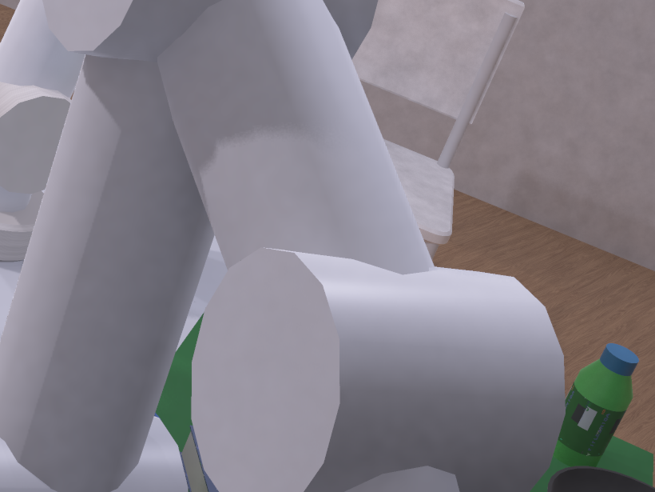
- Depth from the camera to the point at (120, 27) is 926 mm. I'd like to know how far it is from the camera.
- 926 mm
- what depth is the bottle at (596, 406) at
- Around 1826 mm
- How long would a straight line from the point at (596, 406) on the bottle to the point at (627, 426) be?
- Around 3405 mm
